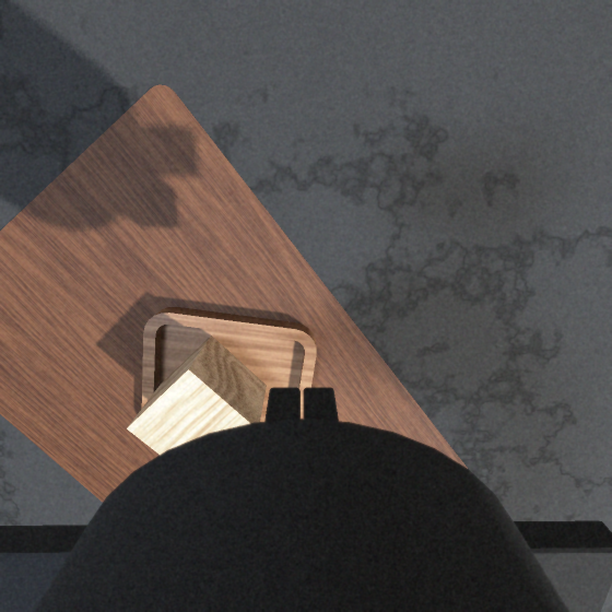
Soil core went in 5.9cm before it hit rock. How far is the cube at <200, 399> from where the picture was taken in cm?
17.1cm
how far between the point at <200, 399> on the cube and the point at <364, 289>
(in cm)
10.5cm
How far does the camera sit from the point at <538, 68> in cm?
17.8cm
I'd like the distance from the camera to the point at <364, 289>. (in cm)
20.7cm
